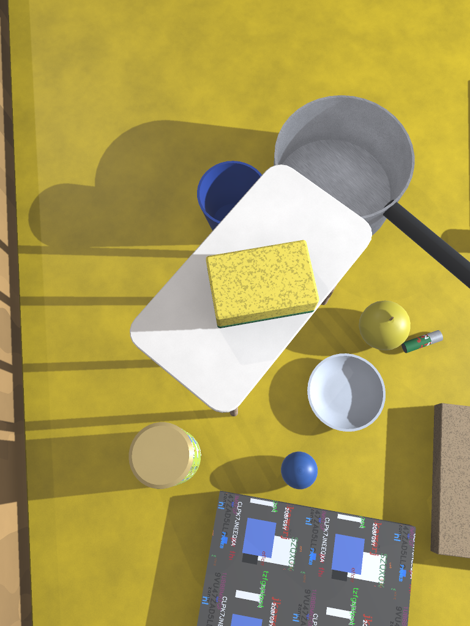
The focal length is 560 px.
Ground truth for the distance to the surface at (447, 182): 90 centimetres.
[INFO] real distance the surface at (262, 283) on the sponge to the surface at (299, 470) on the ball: 30.1 centimetres
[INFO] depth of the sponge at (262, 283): 56.2 centimetres
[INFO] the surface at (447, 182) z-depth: 90 centimetres
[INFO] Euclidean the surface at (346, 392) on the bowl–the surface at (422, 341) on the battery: 13.3 centimetres
